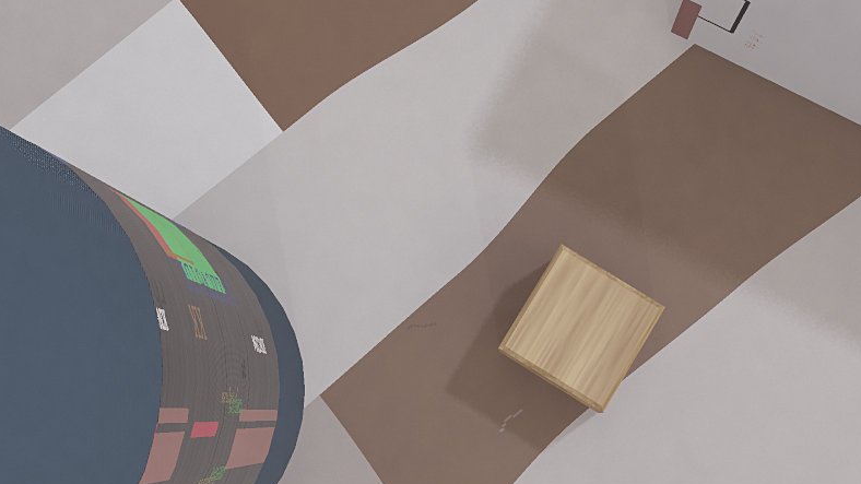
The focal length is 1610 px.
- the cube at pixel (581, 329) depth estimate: 347 millimeters
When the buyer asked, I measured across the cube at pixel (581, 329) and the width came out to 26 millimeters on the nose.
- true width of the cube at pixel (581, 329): 26 millimeters
